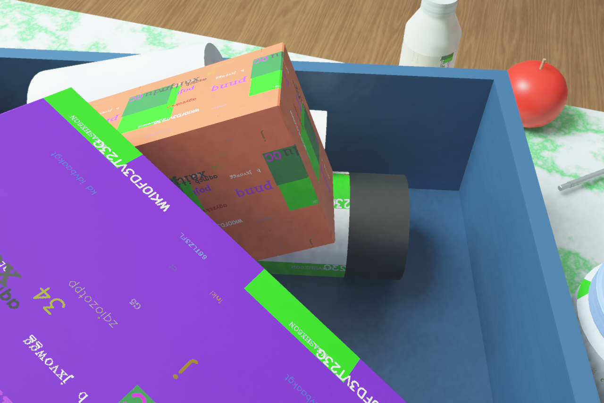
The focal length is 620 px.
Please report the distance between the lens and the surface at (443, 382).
40.8 cm

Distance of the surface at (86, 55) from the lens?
44.1 cm

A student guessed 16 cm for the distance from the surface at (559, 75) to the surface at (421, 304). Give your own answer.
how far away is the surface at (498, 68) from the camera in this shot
167.1 cm

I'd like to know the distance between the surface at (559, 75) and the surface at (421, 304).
25.5 cm

